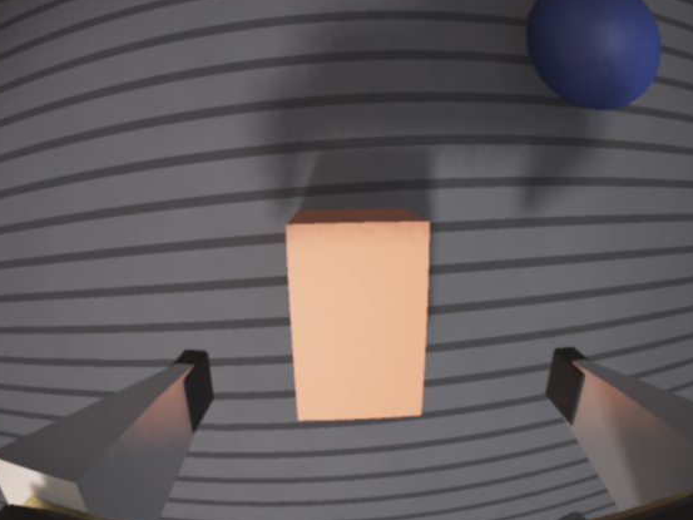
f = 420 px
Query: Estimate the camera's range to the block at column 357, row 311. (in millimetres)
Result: 143
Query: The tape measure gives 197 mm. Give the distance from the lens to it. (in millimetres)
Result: 197
